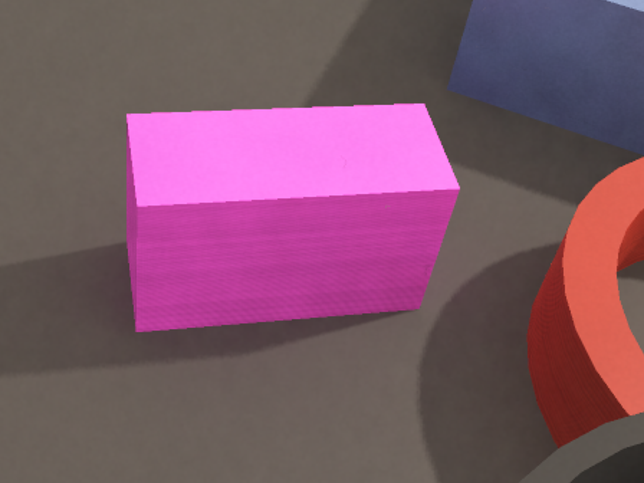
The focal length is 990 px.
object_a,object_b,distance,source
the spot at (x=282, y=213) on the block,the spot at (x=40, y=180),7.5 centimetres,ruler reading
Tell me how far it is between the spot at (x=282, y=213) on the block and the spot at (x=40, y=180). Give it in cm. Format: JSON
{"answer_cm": 7.5}
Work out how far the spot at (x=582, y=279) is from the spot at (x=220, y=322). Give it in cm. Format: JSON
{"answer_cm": 7.6}
